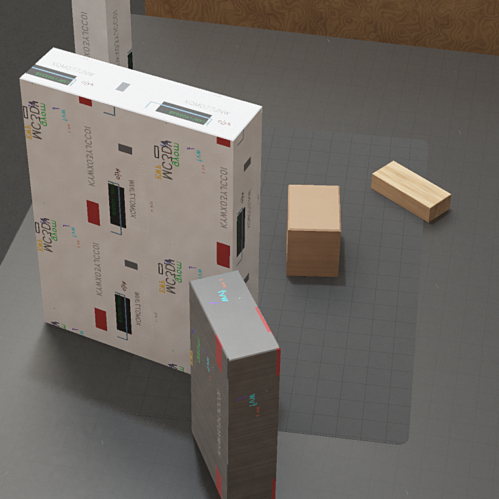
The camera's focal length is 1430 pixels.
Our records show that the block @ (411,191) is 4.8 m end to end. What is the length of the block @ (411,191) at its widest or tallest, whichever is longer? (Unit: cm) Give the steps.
4.8 m can't be right, so I'll go by the picture.
Distance ≈ 143.1 cm
Endpoints: (377, 170), (444, 211)
Apparent size = sqrt((444 - 377)^2 + (211 - 170)^2) = 79 px
Physical size = distance * apparent size / focal length = 143.1 * 79 / 1430 = 7.9 cm
